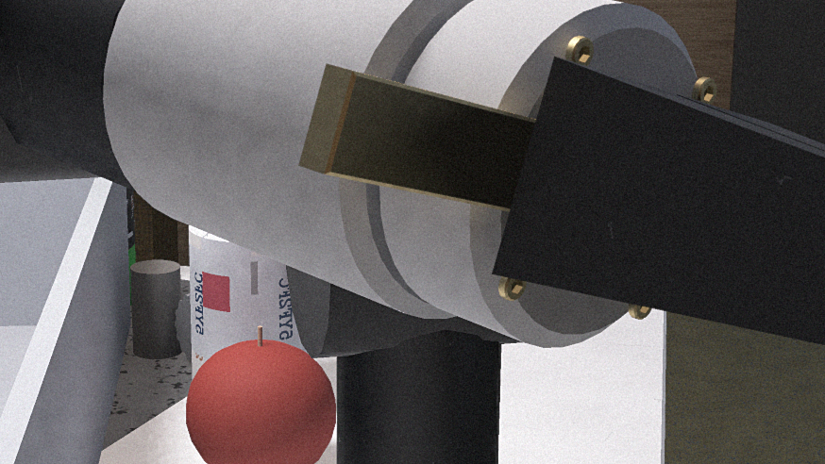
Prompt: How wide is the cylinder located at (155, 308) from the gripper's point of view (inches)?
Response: 1.1

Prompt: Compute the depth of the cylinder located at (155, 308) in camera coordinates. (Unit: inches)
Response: 41.9

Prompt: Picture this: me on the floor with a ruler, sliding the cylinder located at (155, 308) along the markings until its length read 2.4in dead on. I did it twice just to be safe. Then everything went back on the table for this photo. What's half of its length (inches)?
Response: 1.2

